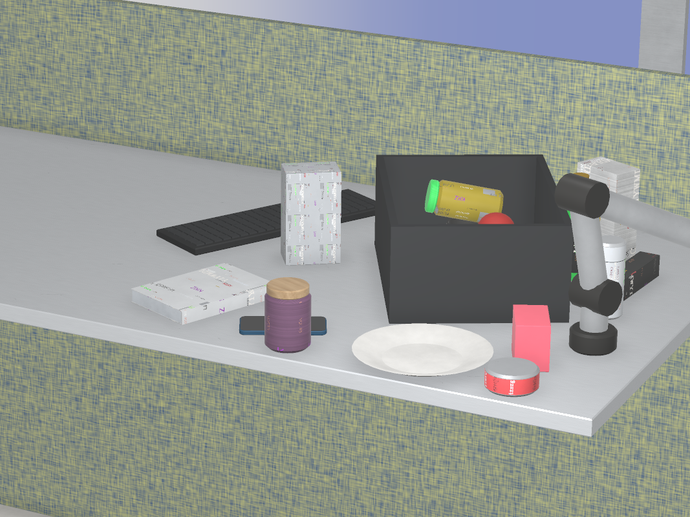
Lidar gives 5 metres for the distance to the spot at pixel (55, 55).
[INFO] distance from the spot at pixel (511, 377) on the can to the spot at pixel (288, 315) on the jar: 0.39 metres
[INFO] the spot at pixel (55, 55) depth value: 5 metres
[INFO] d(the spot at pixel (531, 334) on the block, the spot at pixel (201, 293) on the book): 0.61 metres
